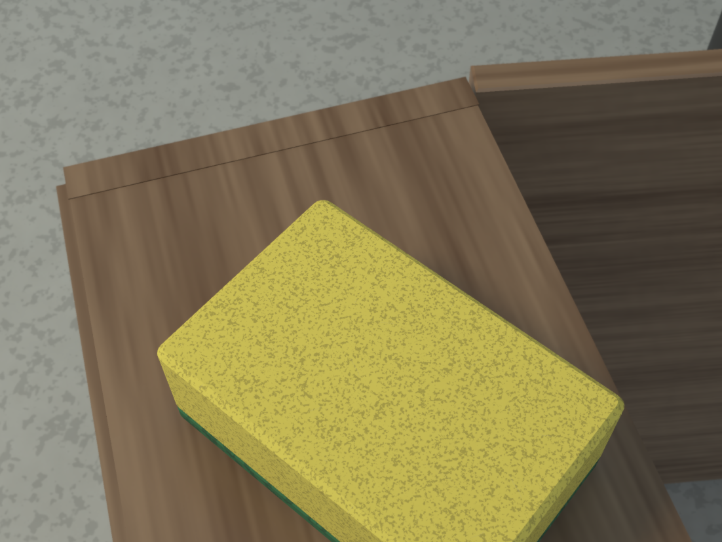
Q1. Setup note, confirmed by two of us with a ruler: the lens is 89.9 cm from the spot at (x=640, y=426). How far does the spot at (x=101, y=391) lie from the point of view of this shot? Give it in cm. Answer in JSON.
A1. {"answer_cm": 41.7}

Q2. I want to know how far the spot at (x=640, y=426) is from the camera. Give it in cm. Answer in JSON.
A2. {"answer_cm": 89.9}

